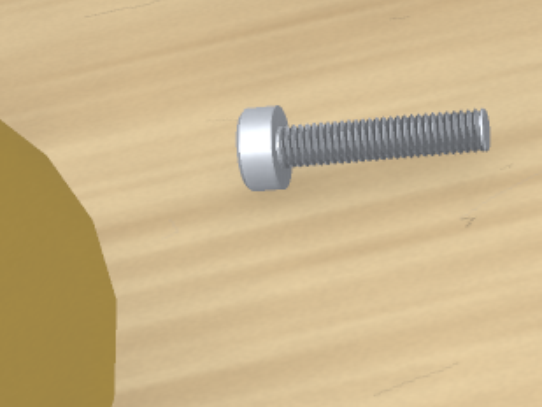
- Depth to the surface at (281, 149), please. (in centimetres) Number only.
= 30.5
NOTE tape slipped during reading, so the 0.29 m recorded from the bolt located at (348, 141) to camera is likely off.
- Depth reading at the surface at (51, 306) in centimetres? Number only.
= 26.2
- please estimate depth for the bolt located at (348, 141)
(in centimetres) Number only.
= 30.3
